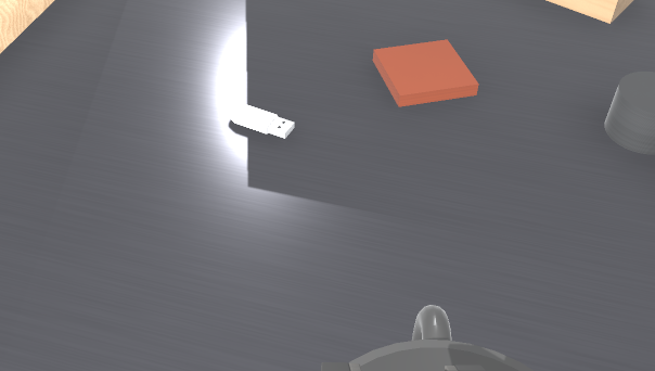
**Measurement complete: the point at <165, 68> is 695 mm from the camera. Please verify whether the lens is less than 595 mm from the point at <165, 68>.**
no

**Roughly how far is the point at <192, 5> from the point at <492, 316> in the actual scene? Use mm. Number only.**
459

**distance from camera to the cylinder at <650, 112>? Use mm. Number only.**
603

